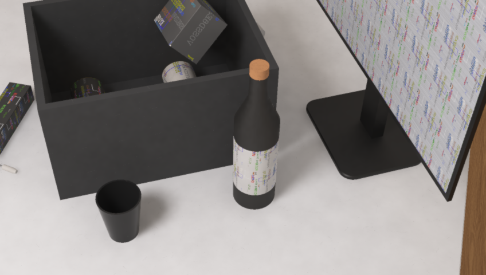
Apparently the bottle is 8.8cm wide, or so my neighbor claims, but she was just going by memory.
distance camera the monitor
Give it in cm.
116.5cm.
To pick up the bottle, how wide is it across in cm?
7.3cm.
